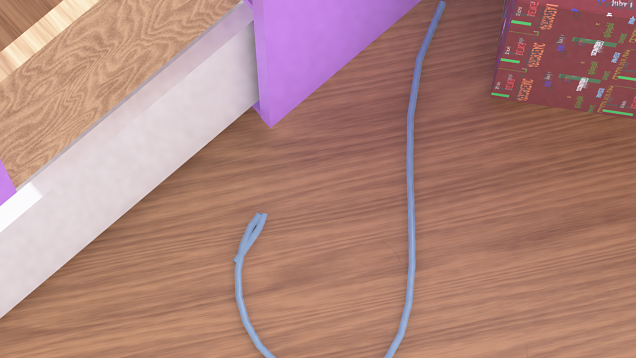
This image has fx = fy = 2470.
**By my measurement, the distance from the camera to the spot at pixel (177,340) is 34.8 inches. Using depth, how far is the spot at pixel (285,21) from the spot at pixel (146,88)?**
2 inches

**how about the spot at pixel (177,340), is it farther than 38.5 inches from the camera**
No

